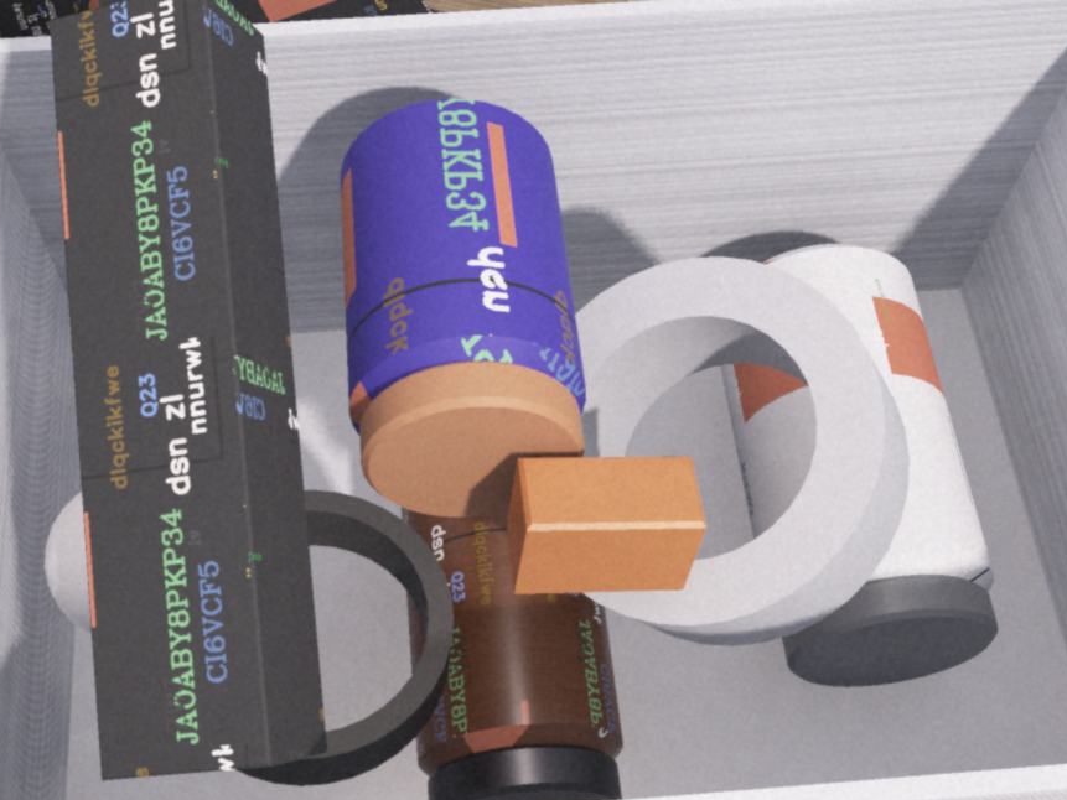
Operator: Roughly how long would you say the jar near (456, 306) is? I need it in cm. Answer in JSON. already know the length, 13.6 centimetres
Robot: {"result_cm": 13.6}
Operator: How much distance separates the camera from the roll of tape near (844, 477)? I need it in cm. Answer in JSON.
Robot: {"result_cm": 42.7}
